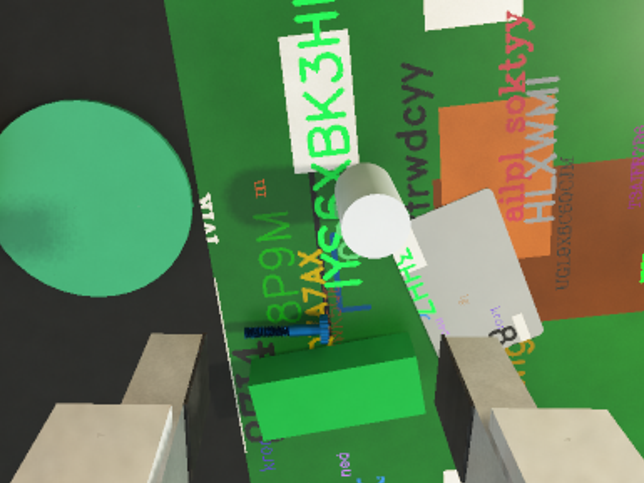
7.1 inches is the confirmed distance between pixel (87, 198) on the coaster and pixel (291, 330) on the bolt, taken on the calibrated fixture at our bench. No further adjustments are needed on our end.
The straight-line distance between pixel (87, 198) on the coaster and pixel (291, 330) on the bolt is 7.1 inches.
